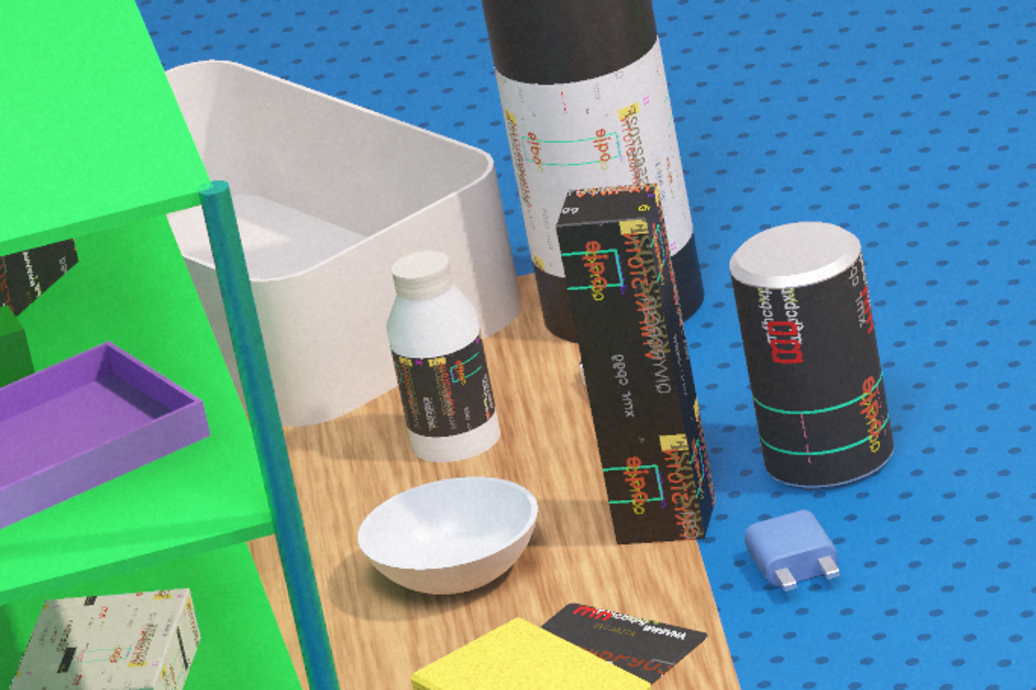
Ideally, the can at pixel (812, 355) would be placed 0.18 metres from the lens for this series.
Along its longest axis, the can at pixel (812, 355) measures 0.13 metres.
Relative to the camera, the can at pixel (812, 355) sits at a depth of 2.95 metres.
